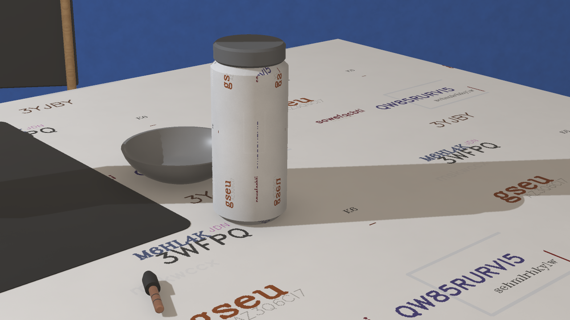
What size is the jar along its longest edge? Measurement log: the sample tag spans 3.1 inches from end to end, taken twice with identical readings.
around 6.3 inches
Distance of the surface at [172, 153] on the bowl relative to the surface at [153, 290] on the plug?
~11 inches
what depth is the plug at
24 inches or so.
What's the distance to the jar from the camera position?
27.4 inches from the camera.
